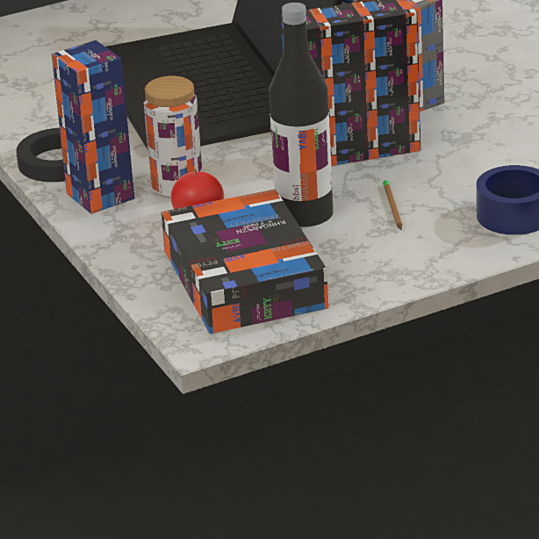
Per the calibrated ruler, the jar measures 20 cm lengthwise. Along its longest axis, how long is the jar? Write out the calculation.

Actual size ~ 20.0 cm, as given
No estimate is needed, so the answer is 20.0 cm.
